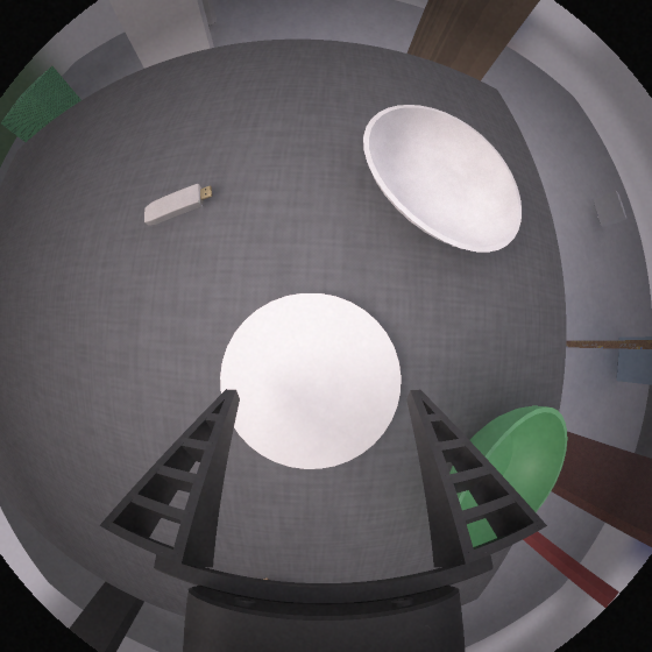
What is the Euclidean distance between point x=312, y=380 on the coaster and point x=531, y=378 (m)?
0.16 m
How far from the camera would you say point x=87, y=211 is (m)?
0.11 m
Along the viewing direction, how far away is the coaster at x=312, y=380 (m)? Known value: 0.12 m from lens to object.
0.12 m
